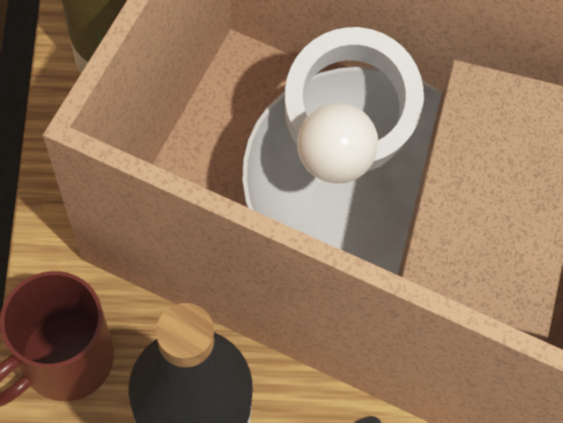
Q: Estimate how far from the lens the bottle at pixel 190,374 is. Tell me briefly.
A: Approximately 63.3 cm.
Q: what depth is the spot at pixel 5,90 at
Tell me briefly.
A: The camera is 171.3 cm from the spot at pixel 5,90.
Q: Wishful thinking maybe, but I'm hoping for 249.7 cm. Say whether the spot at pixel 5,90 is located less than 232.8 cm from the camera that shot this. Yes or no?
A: yes
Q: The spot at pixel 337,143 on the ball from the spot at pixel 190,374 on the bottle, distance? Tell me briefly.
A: roughly 22.8 cm
